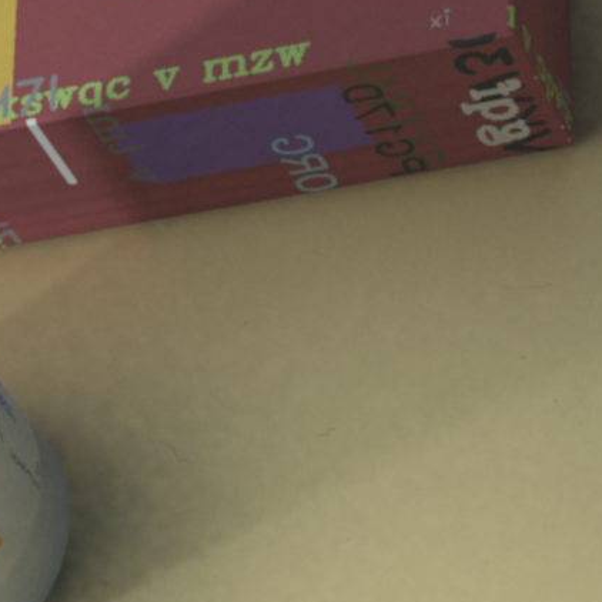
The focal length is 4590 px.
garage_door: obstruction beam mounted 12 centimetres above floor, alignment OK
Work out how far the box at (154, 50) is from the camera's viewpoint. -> 83.7 centimetres
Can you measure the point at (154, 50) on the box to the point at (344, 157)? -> 4.1 centimetres
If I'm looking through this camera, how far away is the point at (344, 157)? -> 84.8 centimetres
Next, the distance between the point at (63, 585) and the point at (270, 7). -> 11.2 centimetres
